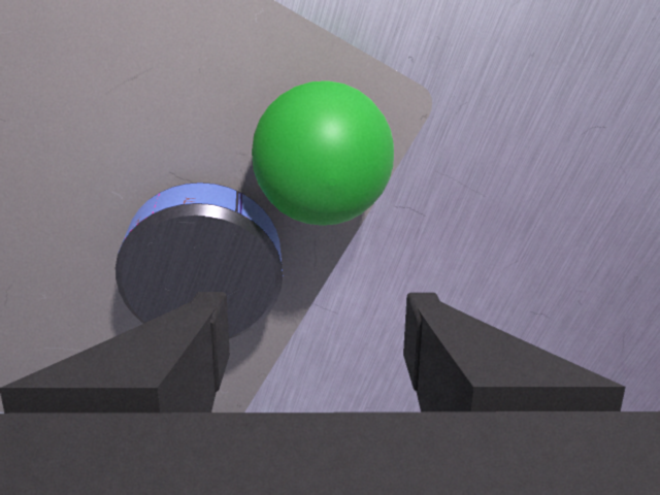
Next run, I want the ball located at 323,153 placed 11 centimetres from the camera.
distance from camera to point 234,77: 26.6 centimetres
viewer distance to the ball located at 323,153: 22.3 centimetres
